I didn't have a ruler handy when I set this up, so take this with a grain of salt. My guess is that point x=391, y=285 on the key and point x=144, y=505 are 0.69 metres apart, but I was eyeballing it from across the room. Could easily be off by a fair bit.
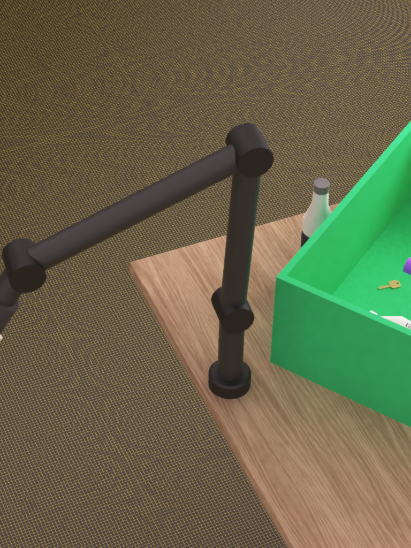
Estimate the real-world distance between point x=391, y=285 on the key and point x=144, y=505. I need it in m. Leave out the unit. 1
